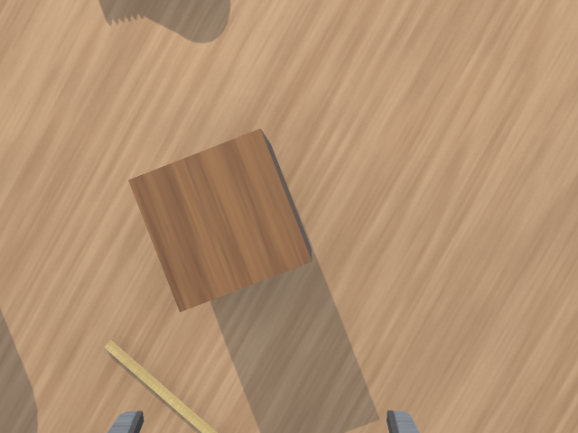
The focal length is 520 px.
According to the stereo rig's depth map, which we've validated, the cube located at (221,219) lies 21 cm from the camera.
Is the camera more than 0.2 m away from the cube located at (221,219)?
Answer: Yes.
